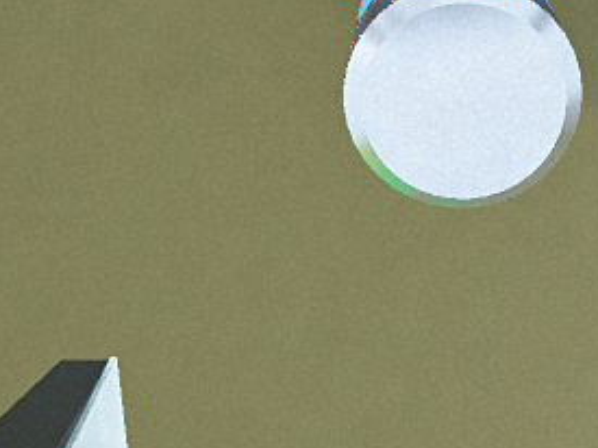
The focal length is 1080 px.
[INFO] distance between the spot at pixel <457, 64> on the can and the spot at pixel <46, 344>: 247 mm
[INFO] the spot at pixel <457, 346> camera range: 411 mm
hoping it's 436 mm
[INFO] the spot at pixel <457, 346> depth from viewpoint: 411 mm
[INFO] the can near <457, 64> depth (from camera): 229 mm
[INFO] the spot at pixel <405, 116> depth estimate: 235 mm
